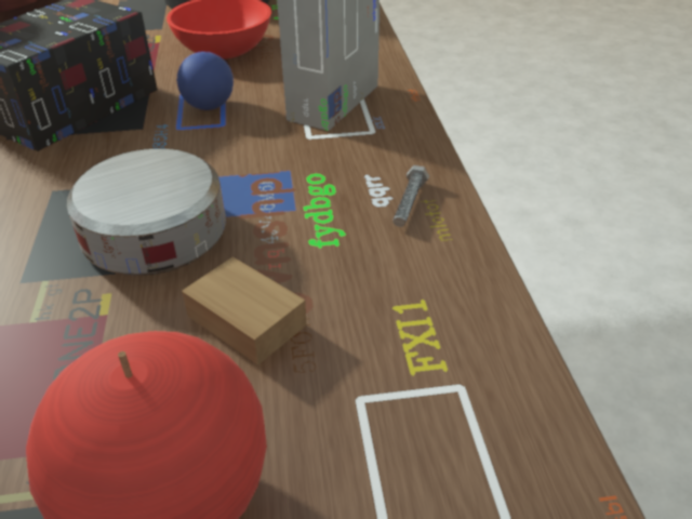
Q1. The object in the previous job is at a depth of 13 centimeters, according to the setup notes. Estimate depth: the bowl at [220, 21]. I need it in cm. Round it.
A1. 63

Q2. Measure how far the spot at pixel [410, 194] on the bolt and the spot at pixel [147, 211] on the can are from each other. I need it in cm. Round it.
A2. 16

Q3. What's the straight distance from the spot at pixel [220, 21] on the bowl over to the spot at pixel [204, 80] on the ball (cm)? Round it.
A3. 17

